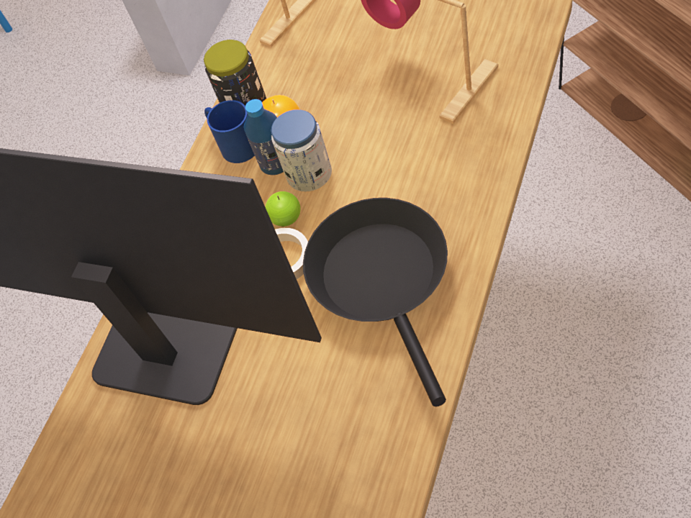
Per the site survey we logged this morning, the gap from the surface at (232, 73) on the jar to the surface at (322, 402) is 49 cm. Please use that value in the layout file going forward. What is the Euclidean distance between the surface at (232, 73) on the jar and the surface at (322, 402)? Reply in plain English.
49 cm

